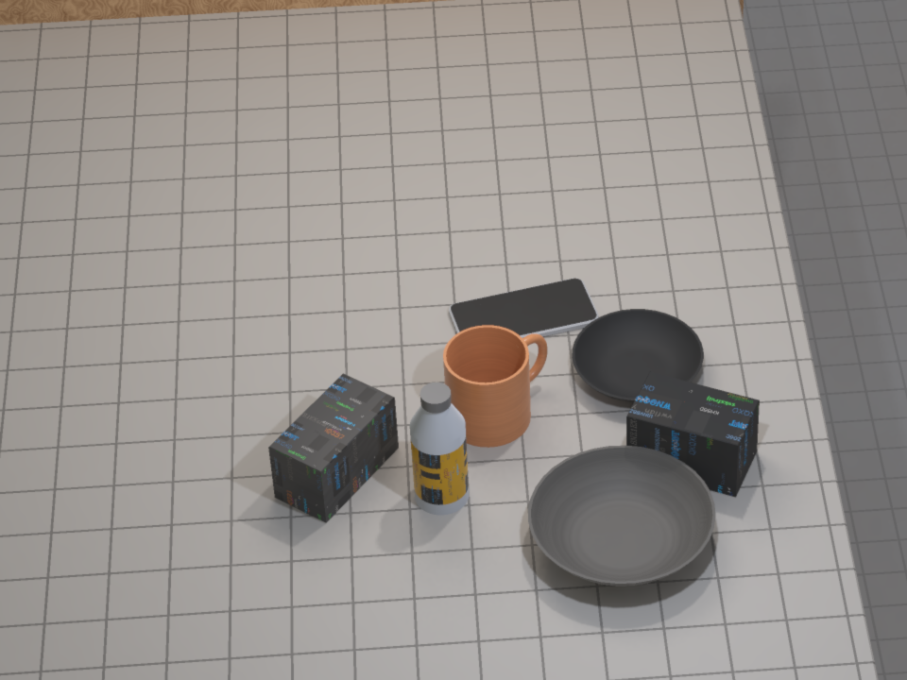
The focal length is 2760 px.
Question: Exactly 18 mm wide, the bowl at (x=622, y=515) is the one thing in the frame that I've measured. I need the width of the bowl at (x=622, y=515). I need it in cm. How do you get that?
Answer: 18 mm can't be right, so I'll go by the picture.
Distance from the camera ≈ 272.6 cm
Endpoints: (528, 516), (715, 516)
Span in the image = 715 − 528 = 187 px
Actual span = distance from the camera × span in the image / focal length = 272.6 × 187 / 2760 = 18.5 cm
